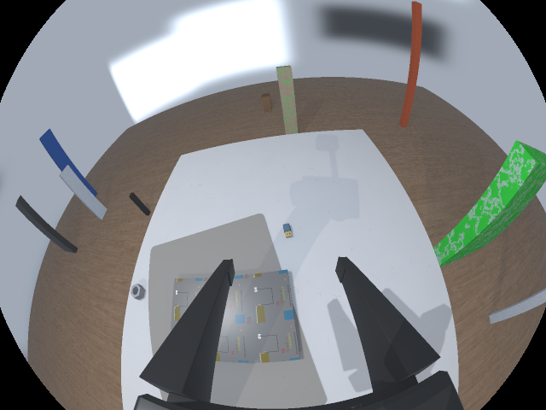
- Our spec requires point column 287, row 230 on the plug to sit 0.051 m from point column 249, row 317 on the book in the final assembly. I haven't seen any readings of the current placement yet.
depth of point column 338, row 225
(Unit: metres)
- About 0.355 m
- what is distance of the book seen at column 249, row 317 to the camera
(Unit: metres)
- About 0.256 m
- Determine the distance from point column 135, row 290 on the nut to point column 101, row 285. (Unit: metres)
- About 1.442 m
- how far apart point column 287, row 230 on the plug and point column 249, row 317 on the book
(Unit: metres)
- About 0.18 m
